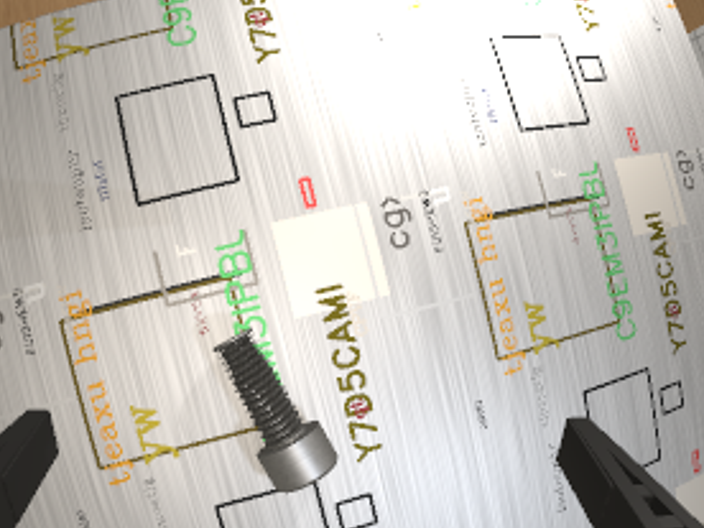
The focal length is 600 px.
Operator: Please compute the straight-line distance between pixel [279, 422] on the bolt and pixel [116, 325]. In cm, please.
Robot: Looks like 8.6 centimeters.
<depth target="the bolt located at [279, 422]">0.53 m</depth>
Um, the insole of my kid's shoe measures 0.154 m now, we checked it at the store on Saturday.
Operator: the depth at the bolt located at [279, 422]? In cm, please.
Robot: 53 centimeters.
